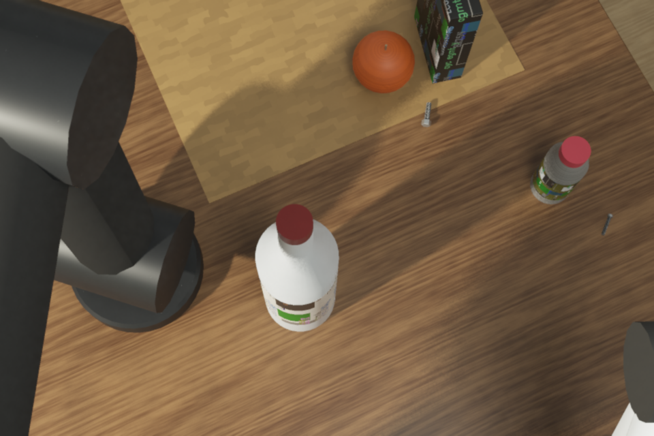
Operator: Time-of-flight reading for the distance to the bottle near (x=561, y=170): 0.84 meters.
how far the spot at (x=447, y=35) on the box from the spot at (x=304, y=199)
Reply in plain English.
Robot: The vector from the spot at (x=447, y=35) on the box to the spot at (x=304, y=199) has a length of 0.198 meters.
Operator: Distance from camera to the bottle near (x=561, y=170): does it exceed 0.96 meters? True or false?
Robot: false
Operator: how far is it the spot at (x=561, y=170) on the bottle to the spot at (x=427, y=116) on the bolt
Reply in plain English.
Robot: A straight line from the spot at (x=561, y=170) on the bottle to the spot at (x=427, y=116) on the bolt would be 0.147 meters long.
